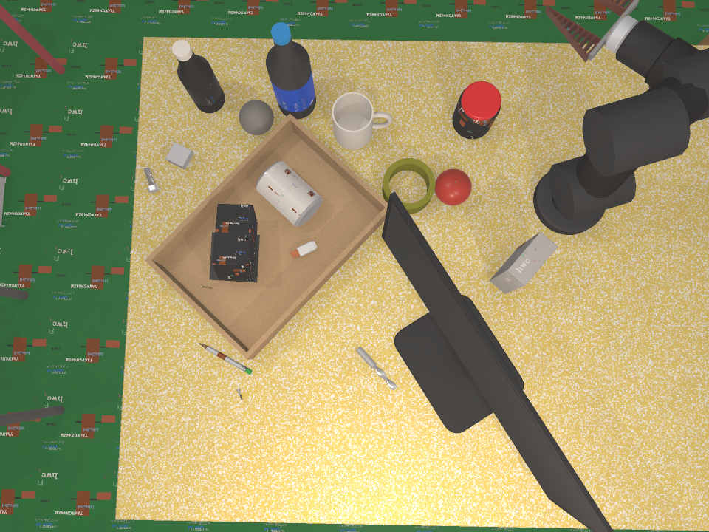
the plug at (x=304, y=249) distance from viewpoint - 1.35 m
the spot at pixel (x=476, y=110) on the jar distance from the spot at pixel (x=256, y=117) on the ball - 0.41 m
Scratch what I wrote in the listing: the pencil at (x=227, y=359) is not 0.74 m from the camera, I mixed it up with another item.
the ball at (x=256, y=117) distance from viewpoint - 1.33 m
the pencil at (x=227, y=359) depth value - 1.33 m
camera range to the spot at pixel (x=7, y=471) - 2.18 m
